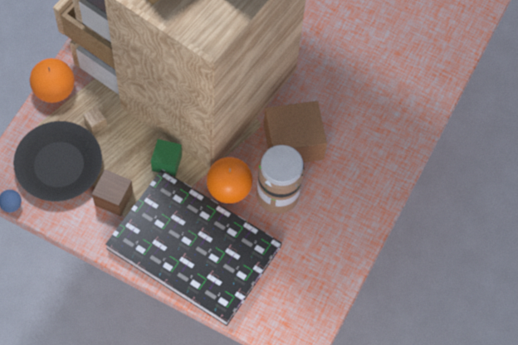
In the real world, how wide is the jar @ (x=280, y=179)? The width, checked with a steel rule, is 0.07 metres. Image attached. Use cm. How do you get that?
Real size ≈ 7.0 cm (your figure)
No estimate is needed, so the answer is 7.0 cm.
